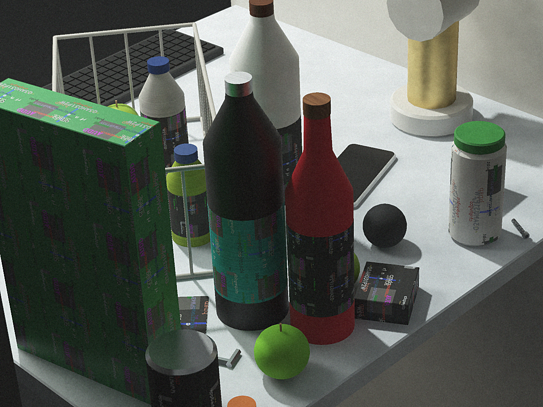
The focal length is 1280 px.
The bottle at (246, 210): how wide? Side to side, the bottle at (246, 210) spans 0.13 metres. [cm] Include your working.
True span ≈ 13.0 cm (from the question)
So the width is 13.0 cm.
